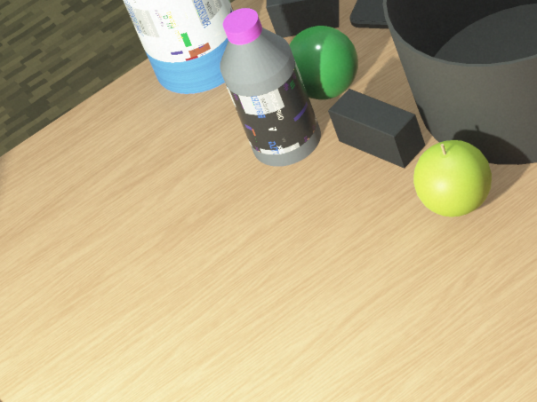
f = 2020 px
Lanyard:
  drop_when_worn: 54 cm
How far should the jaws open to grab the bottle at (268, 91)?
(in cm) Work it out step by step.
Depth ≈ 167.3 cm
Endpoints: (232, 100), (298, 73)
Span in the image = √((298 − 232)² + (100 − 73)²) = 71 px
Physical span = depth × span in the image ÷ focal length = 167.3 × 71 ÷ 2020 = 5.9 cm
